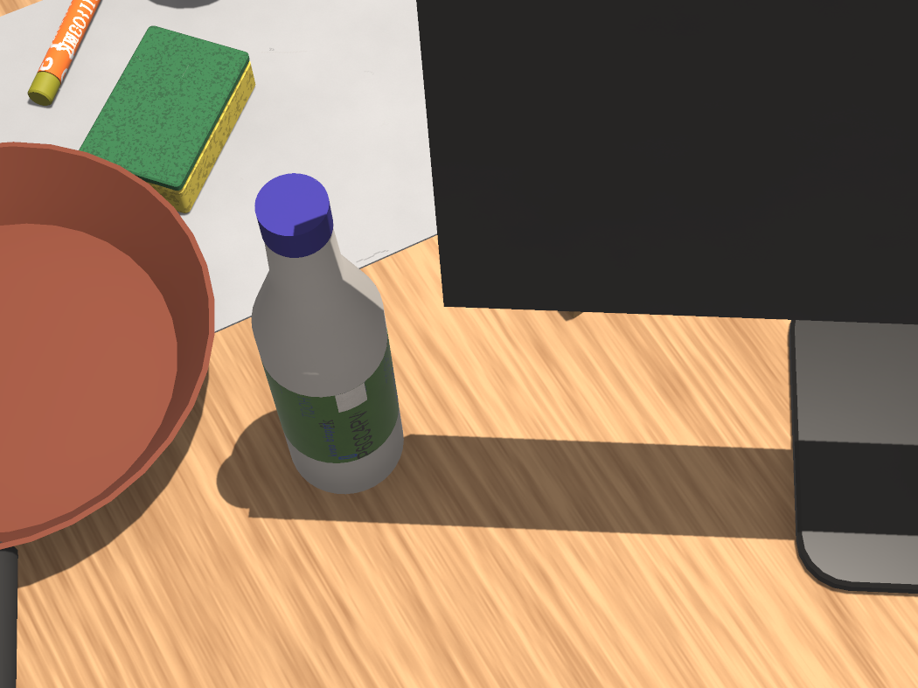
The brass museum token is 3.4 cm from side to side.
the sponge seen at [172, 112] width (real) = 6.9 cm.
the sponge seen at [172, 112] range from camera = 92.9 cm.
